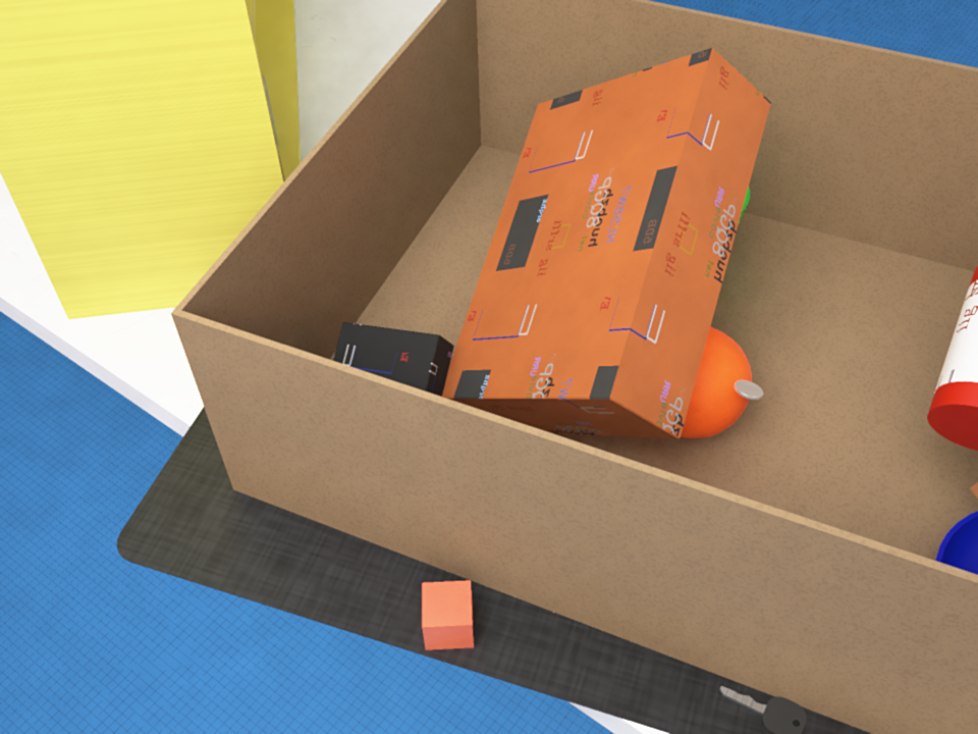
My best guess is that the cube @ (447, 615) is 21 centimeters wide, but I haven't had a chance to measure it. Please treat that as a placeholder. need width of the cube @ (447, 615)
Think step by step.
Depth ~ 61.9 cm
Endpoints: (421, 616), (471, 614)
Apparent size = sqrt((471 - 421)**2 + (616 - 614)**2) = 50 px
Focal length ~ 1070 px
Actual size = depth * apparent size / focal length = 61.9 * 50 / 1070 = 2.9 cm
